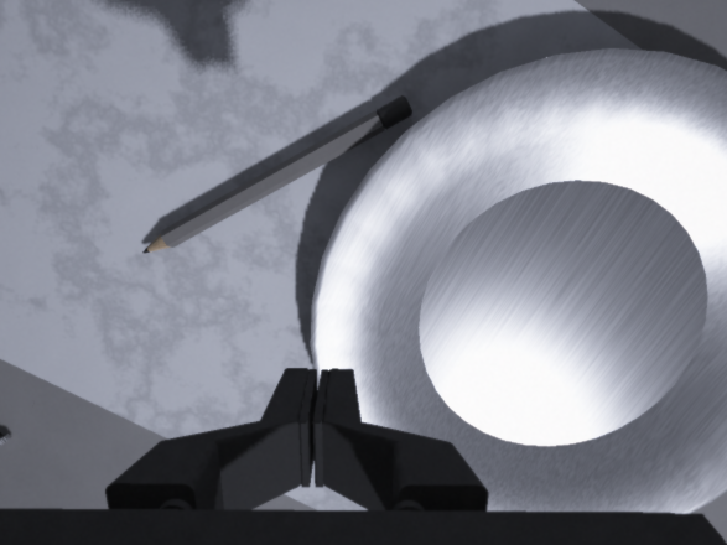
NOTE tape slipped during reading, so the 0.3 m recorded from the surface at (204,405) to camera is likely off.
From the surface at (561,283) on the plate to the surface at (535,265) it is 0.016 m.
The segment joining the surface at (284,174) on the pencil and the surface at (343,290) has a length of 0.057 m.
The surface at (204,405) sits 0.259 m from the camera.
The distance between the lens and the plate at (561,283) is 0.236 m.
